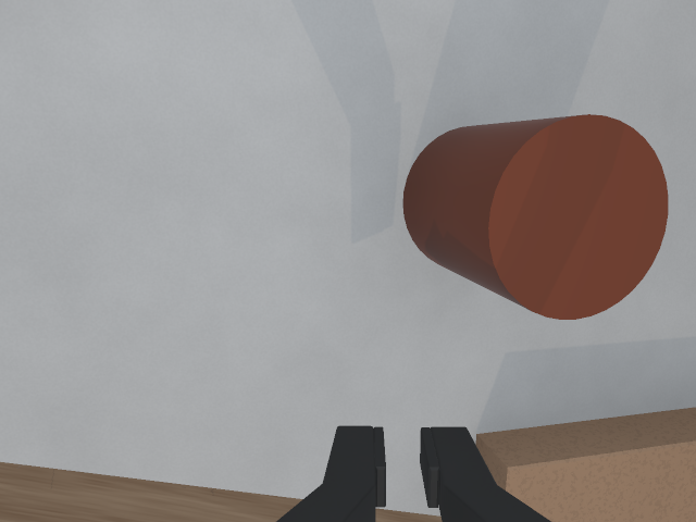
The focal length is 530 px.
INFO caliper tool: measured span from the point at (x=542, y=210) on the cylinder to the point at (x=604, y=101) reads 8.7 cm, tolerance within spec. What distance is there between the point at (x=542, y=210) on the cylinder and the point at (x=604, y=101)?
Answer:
8.7 cm
